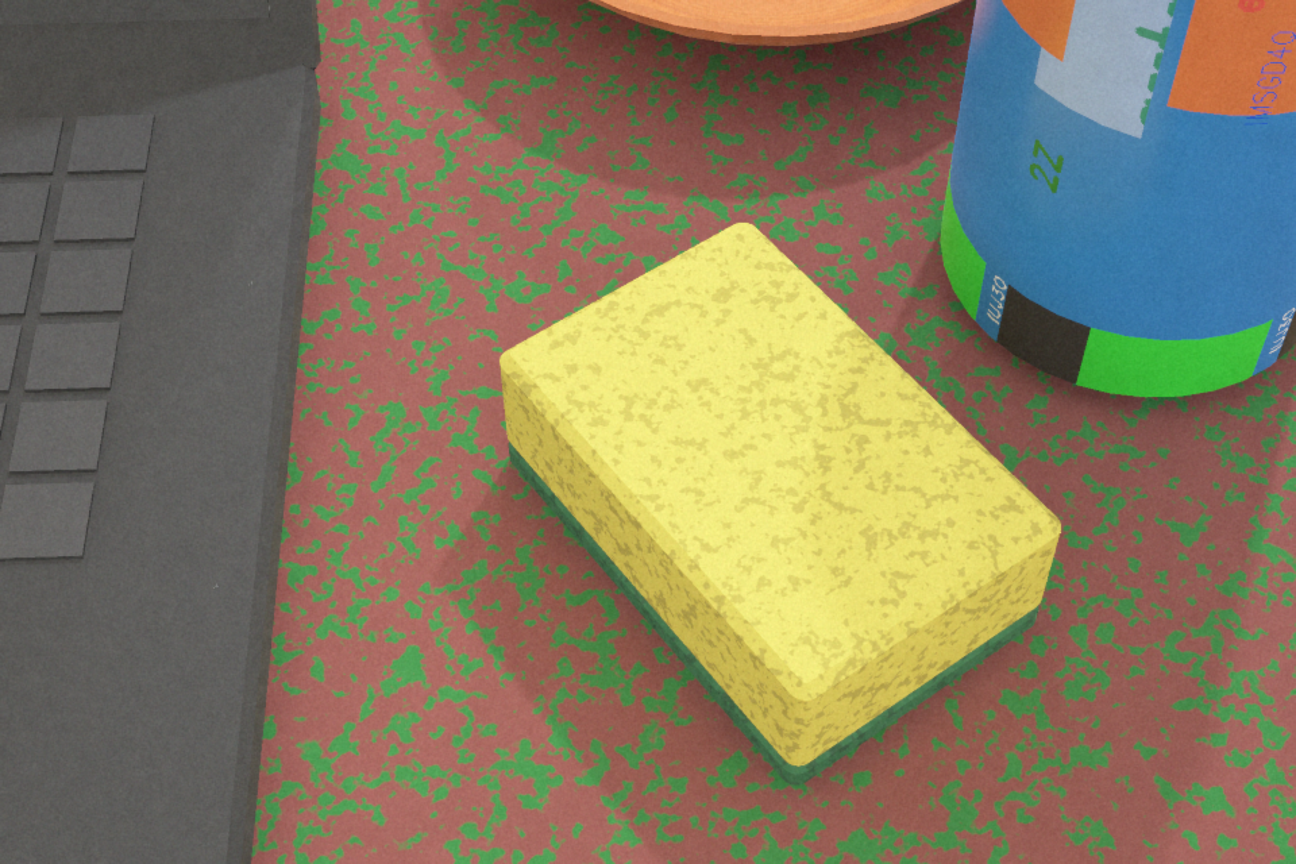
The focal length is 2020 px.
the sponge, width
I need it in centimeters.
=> about 6.4 cm
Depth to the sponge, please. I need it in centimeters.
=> about 34 cm
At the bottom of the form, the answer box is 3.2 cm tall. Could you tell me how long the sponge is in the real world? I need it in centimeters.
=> about 9.2 cm
